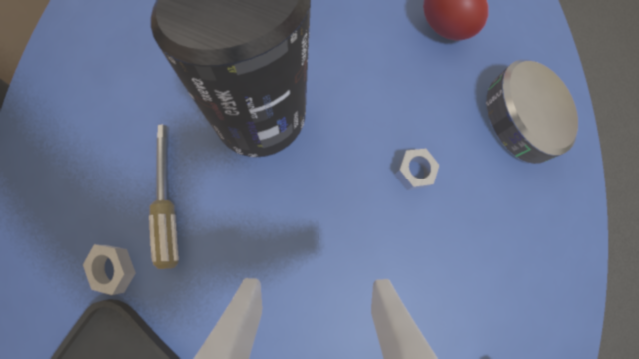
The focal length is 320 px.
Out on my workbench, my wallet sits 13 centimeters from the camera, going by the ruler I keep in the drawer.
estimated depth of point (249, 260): 20.2 centimeters
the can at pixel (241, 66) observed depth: 10.6 centimeters
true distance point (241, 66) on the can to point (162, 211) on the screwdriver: 12.6 centimeters
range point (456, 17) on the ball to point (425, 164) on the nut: 11.8 centimeters
